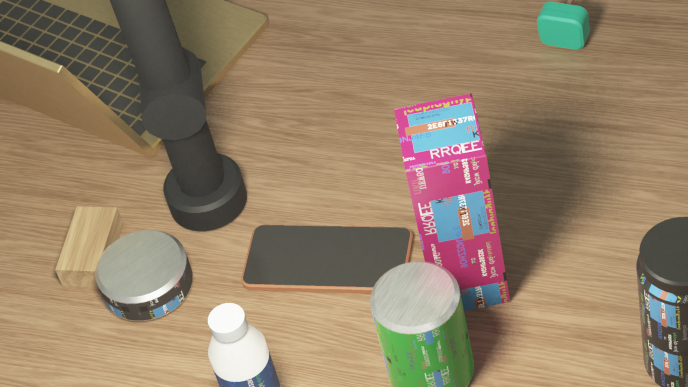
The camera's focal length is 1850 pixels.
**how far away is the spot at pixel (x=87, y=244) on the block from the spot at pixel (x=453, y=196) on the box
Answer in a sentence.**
That's roughly 0.39 m.

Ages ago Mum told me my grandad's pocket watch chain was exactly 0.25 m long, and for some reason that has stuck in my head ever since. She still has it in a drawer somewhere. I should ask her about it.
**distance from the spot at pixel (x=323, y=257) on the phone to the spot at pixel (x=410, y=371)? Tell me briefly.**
Estimated: 0.19 m.

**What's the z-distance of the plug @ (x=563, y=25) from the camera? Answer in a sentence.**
The plug @ (x=563, y=25) sits about 1.79 m away.

